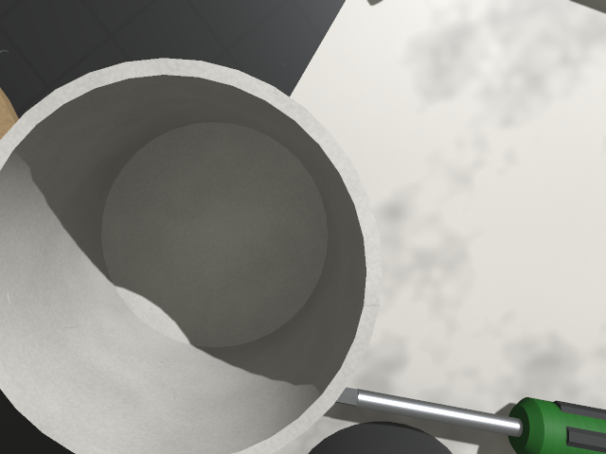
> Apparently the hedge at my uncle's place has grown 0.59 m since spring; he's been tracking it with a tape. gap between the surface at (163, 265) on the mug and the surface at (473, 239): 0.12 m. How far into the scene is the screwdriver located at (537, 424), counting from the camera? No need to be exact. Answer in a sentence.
It's 0.19 m away.
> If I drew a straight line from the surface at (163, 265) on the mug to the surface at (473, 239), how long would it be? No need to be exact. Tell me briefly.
Straight line: 0.12 m.
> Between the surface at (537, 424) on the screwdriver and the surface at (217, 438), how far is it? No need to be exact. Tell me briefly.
Straight line: 0.12 m.
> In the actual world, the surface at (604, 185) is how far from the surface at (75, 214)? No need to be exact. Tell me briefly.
0.19 m
